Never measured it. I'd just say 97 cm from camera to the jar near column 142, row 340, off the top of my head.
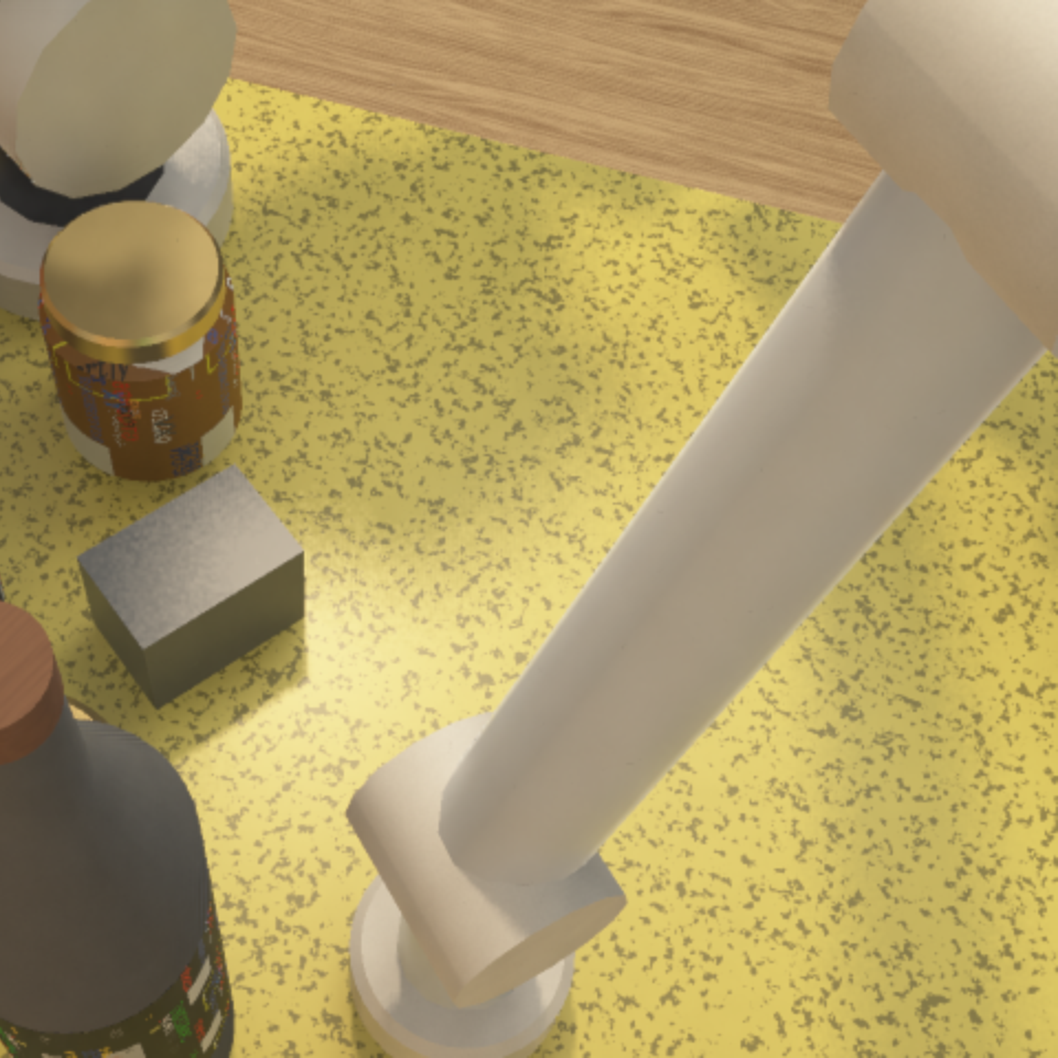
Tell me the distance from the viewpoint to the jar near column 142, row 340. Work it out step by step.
True size ≈ 7.2 cm
Edges: (52, 362), (234, 319)
Size in the image = √((234 − 52)² + (362 − 319)²) = 187 px
Focal length ≈ 1710 px
Depth = focal length × true size ÷ size in the image = 1710 × 7.2 ÷ 187 = 65.8 cm
